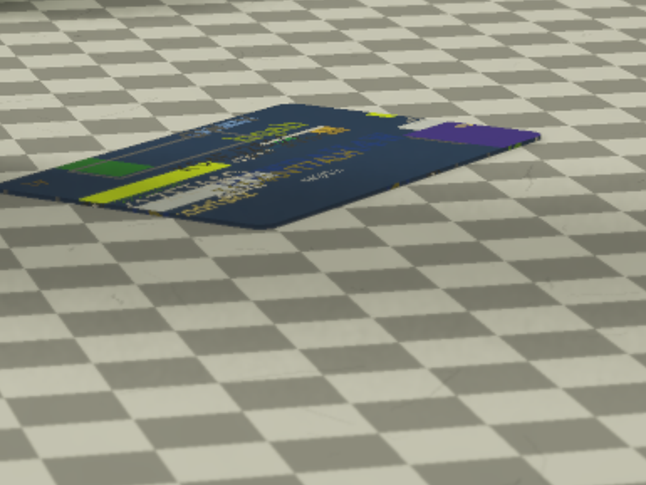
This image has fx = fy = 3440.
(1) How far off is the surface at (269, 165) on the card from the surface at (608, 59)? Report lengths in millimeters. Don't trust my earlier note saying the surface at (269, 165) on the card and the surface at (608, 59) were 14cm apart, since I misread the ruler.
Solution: 122
